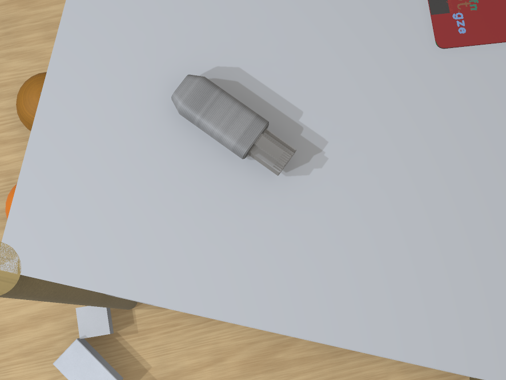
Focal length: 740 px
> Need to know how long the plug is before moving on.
It's 53 millimeters long.
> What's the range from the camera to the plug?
I'd estimate 294 millimeters.
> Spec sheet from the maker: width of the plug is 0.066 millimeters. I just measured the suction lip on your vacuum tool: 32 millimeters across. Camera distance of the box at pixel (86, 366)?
Somewhere near 788 millimeters.
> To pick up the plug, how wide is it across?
About 18 millimeters, going by the photo. Is 0.066 millimeters a typo?
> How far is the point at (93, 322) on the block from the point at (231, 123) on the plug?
Straight line: 561 millimeters.
